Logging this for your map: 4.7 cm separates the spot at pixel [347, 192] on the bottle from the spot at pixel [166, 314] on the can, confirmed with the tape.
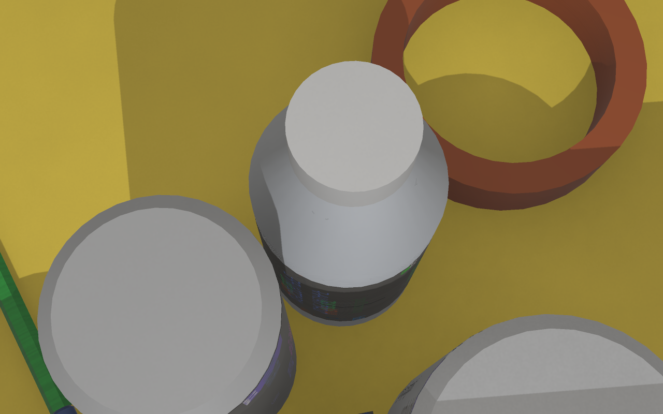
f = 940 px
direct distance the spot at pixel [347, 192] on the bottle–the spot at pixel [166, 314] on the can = 4.7 cm.
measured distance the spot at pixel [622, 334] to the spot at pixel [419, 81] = 15.8 cm.
